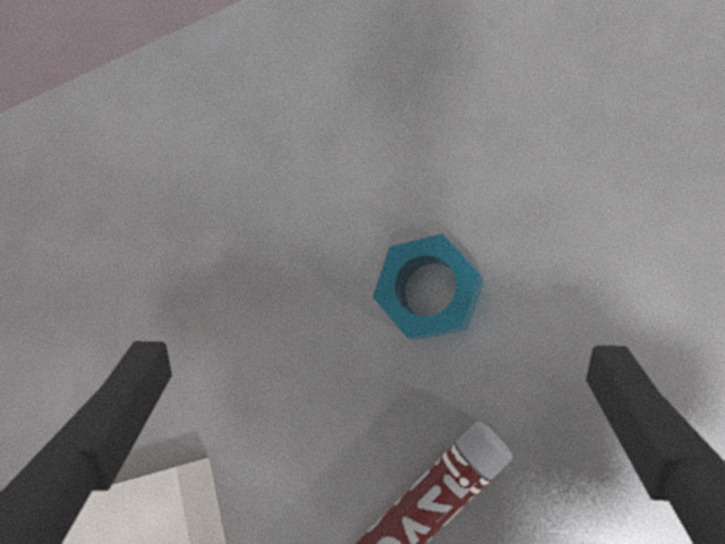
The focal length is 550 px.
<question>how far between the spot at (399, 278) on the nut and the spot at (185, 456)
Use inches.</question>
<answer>approximately 4.4 in</answer>
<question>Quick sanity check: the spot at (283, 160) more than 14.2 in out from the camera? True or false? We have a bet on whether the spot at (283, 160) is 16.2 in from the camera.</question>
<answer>false</answer>
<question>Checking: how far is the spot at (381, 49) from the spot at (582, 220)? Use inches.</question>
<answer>approximately 4.1 in</answer>
